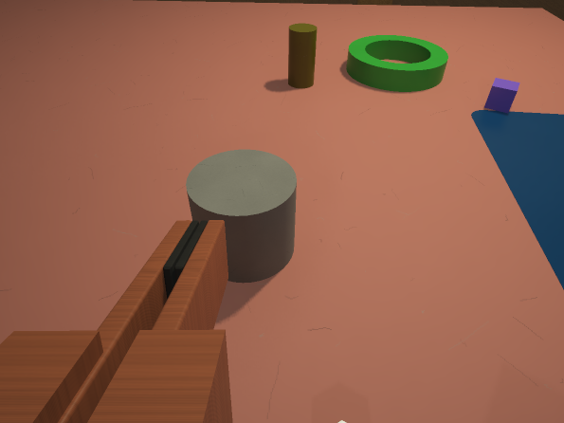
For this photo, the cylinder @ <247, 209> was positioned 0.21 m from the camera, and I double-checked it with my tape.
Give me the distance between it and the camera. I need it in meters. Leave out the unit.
0.21

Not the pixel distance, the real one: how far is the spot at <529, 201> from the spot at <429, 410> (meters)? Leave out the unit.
0.2

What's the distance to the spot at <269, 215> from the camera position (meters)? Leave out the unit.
0.21

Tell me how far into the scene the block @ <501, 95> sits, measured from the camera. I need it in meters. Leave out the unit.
0.4

